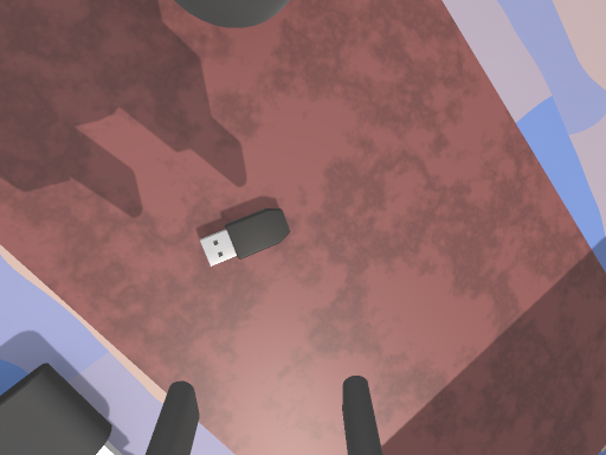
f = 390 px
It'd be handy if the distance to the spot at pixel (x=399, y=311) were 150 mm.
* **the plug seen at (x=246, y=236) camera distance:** 168 mm
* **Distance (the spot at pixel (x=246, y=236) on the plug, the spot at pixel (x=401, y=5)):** 131 mm
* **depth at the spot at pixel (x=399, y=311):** 201 mm
